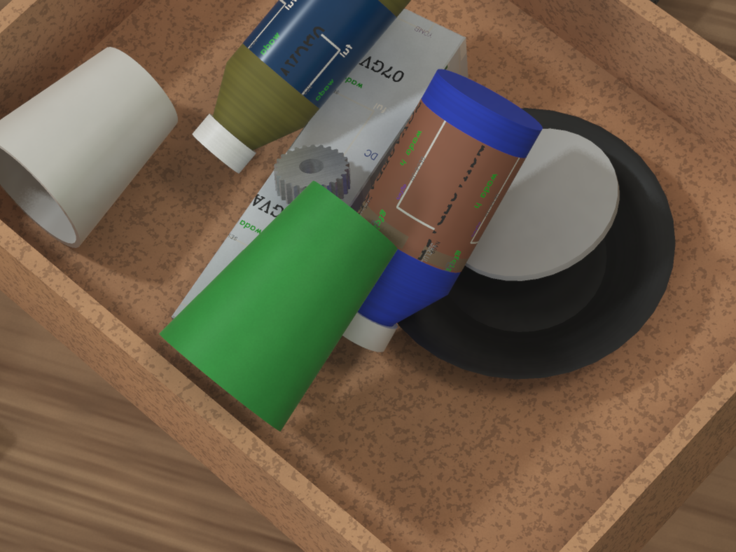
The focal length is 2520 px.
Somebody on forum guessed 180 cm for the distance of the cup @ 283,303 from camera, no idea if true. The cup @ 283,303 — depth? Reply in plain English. The cup @ 283,303 has a depth from the camera of 111.3 cm.
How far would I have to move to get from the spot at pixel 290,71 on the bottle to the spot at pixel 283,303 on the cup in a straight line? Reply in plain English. A straight line from the spot at pixel 290,71 on the bottle to the spot at pixel 283,303 on the cup would be 14.5 cm long.
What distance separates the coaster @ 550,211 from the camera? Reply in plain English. The distance between the lens and the coaster @ 550,211 is 121.7 cm.
